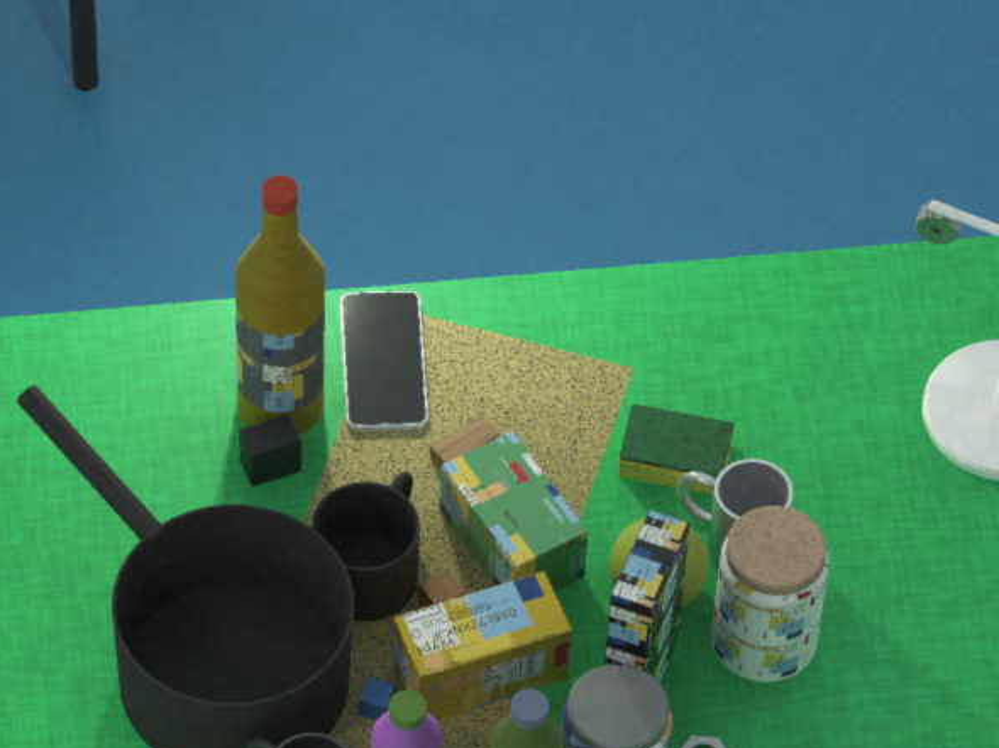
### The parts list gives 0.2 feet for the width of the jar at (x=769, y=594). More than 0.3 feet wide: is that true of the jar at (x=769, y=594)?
No

